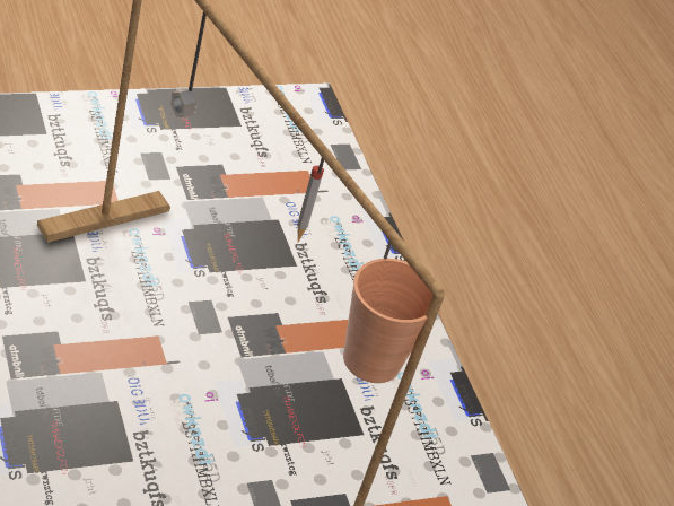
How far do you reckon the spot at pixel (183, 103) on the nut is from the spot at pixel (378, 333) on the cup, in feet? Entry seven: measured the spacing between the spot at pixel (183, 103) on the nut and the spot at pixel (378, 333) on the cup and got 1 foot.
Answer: 1 foot
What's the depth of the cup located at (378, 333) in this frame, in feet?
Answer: 3.2 feet
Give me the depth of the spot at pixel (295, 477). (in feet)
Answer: 4.1 feet
